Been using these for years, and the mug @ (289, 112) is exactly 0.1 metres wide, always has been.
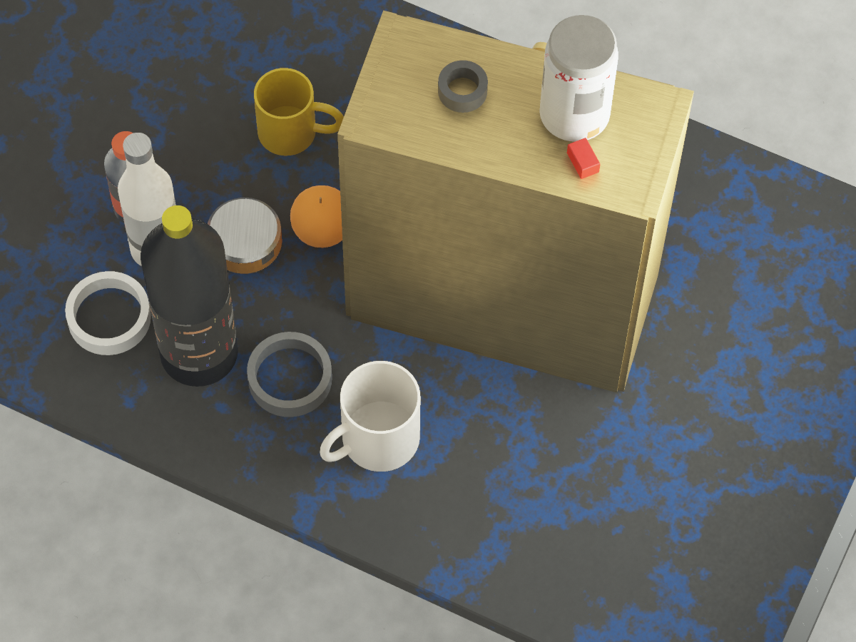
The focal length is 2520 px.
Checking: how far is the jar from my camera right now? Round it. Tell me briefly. The depth is 2.5 metres.
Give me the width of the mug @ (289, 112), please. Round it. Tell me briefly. 0.1 metres wide.
